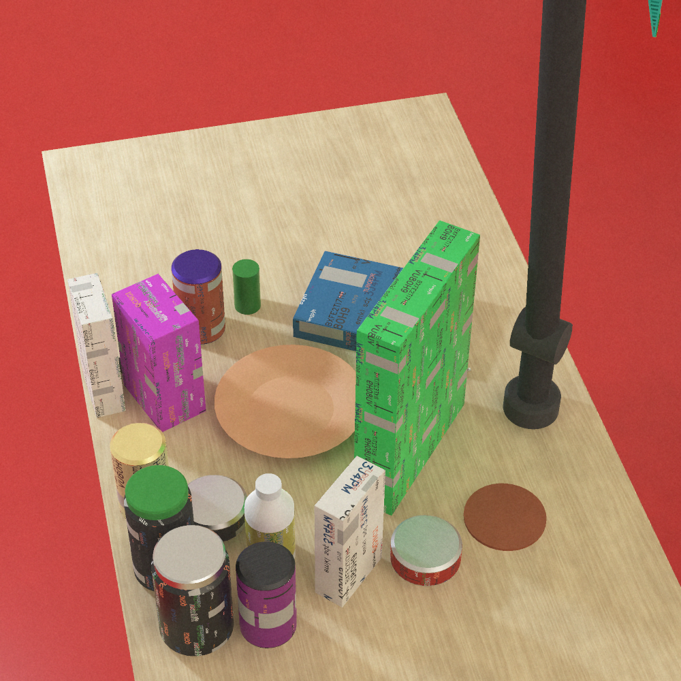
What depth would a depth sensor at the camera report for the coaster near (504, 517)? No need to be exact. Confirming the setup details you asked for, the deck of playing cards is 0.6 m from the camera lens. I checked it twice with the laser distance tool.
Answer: 1.9 m.
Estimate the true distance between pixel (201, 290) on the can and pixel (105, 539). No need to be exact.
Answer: 0.8 m.
